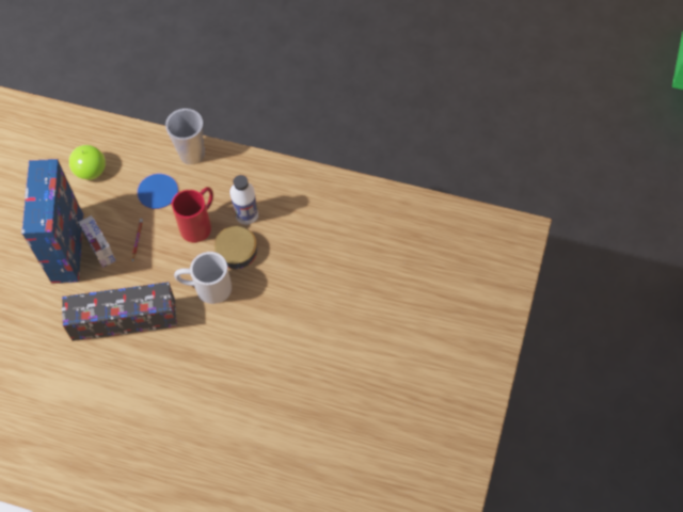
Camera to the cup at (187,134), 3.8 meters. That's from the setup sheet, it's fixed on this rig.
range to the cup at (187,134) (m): 3.8
